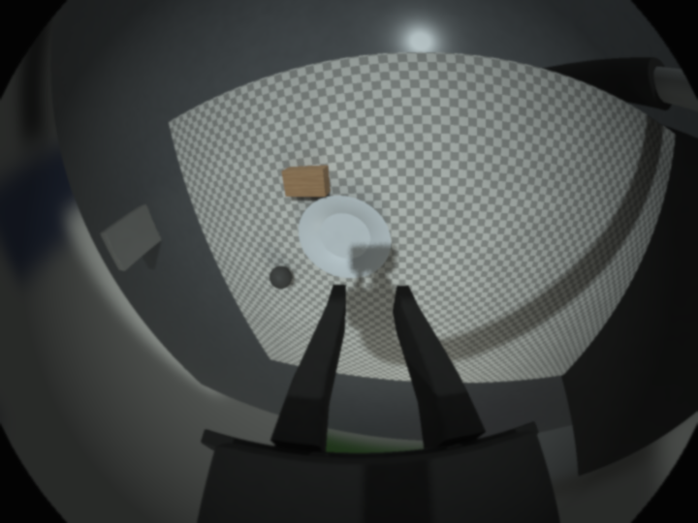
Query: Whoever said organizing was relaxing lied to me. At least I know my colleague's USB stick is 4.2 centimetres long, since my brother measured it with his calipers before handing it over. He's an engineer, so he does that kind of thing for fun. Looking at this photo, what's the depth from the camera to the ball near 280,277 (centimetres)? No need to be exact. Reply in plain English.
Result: Relative to the camera, the ball near 280,277 sits at a depth of 41 centimetres.
